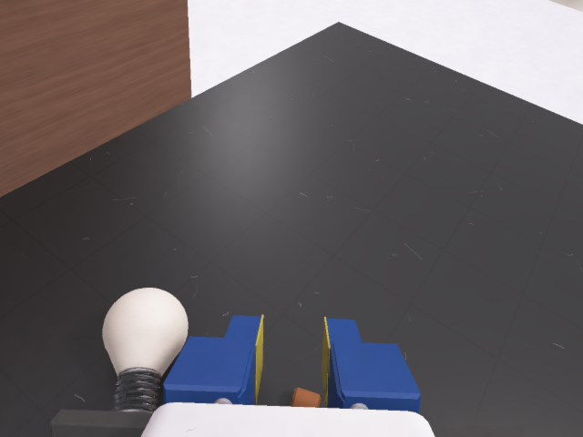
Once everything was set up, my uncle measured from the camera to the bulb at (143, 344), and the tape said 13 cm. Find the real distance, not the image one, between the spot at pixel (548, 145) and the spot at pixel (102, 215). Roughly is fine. Straight line: 27 cm.
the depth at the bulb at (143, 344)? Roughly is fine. 13 cm, as you mentioned.
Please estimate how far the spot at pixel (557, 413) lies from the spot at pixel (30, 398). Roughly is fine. It comes to 18 cm.
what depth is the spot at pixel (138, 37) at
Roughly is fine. The depth is 44 cm.
